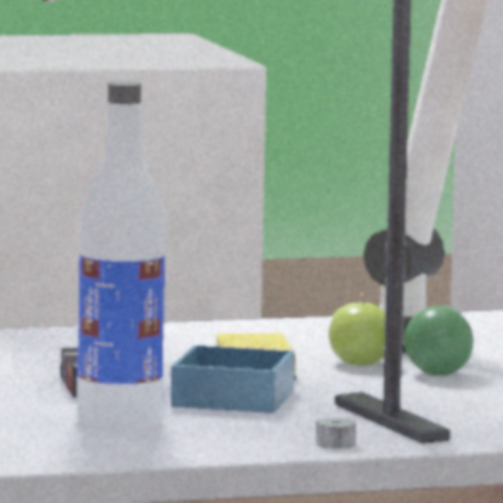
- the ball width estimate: 0.06 m
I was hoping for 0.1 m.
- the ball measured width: 0.06 m
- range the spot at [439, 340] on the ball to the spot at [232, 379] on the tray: 0.23 m
